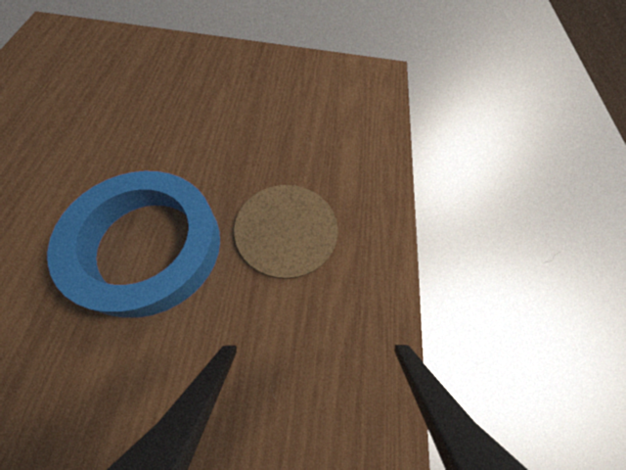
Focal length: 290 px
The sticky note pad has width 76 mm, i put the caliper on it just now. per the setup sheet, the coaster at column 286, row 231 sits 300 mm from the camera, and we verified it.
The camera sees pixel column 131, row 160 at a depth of 330 mm.
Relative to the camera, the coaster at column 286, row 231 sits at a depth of 300 mm.
